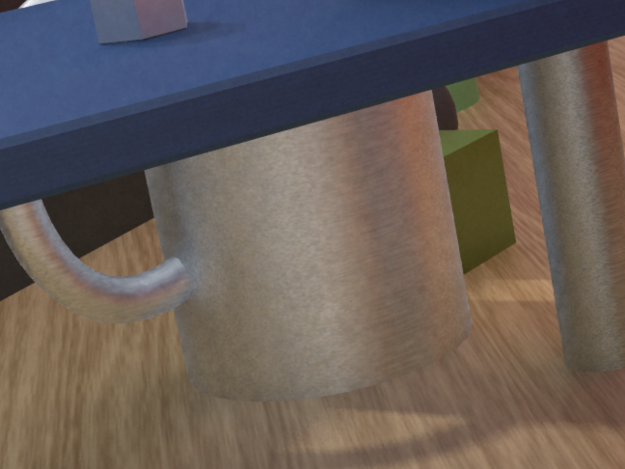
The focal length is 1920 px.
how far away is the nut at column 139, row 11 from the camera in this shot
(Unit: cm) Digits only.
27.3
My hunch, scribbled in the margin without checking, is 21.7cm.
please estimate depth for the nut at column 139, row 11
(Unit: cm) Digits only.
27.3
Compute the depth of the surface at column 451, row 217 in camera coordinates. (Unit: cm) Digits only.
42.3
